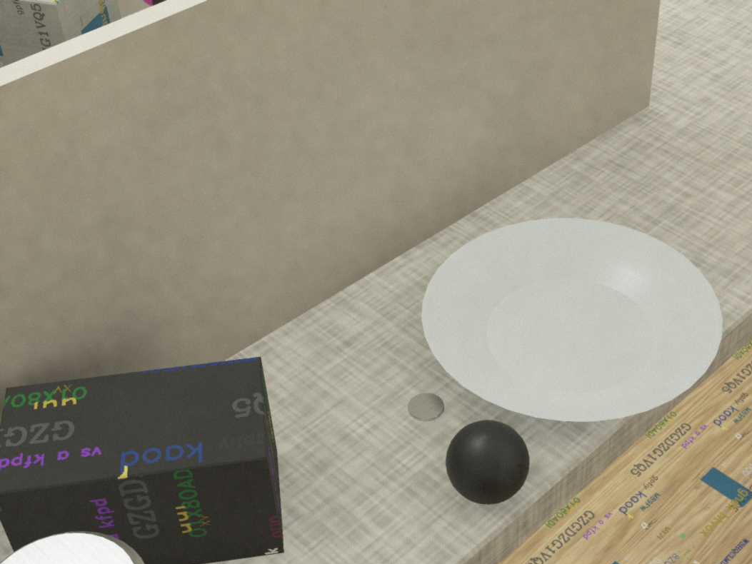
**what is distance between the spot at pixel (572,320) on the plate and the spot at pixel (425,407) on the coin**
~0.109 metres

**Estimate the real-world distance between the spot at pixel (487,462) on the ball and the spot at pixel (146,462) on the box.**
~0.162 metres

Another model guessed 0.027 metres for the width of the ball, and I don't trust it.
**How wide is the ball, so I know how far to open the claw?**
~0.042 metres

